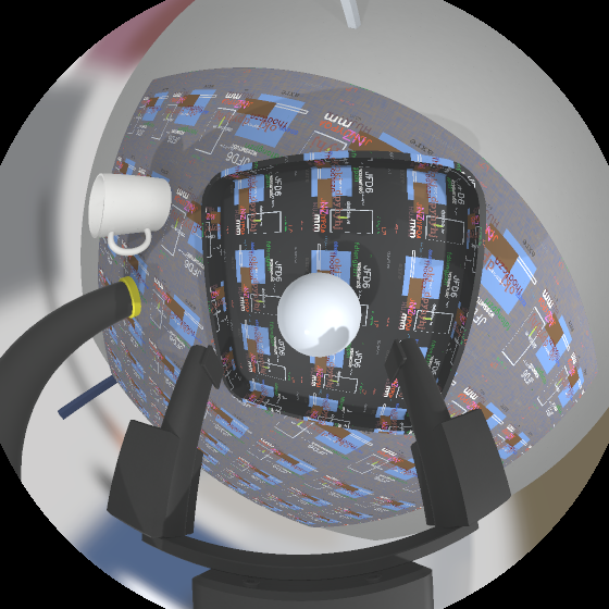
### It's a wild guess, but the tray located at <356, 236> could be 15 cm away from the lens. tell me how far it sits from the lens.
18.4 cm

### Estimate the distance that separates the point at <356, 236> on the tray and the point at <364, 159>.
7.3 cm

